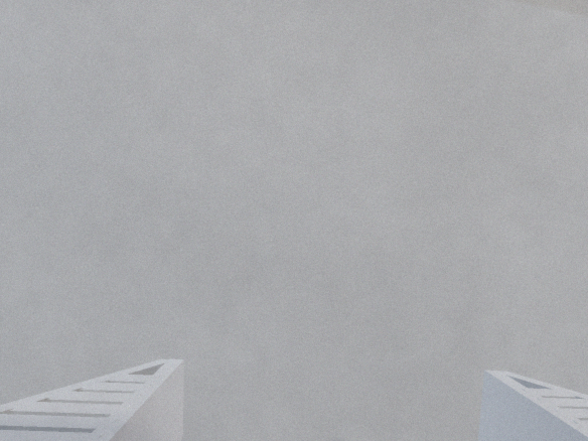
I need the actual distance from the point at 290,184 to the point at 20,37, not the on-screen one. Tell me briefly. Straight line: 11.2 cm.
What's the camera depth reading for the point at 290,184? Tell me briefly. 20.2 cm, roughly.
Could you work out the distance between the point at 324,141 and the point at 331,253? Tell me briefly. Approximately 4.2 cm.
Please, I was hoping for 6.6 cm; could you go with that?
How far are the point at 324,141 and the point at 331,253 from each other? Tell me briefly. approx 4.2 cm
